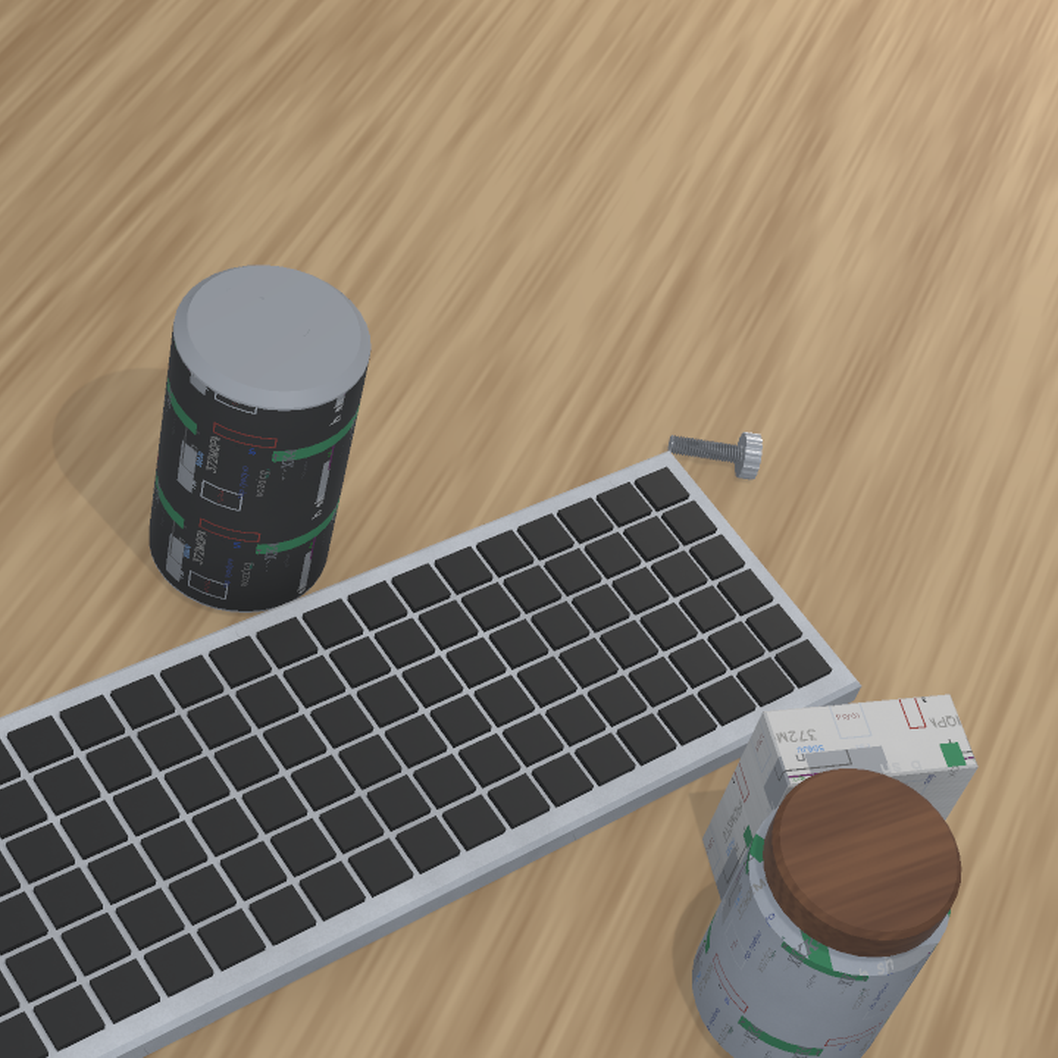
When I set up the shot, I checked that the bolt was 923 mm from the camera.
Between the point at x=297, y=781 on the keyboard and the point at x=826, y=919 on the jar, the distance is 190 mm.
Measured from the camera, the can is 752 mm away.
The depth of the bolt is 923 mm.
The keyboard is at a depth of 772 mm.
